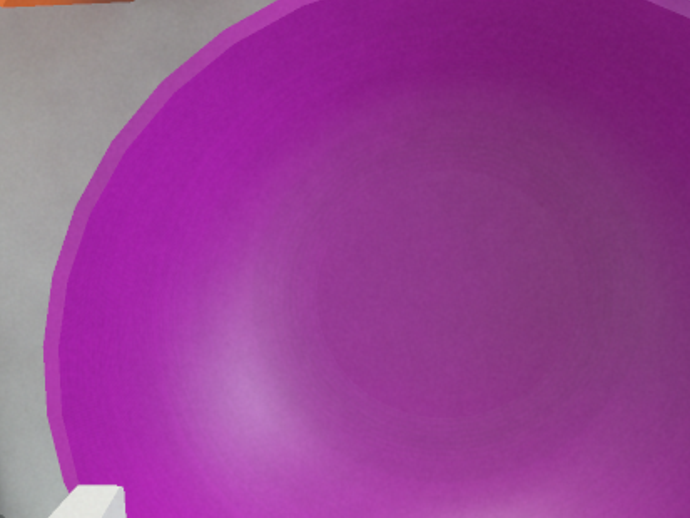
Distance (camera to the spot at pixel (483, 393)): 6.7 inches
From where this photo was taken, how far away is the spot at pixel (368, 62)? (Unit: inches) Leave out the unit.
5.5
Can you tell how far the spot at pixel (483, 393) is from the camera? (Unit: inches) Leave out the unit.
6.7
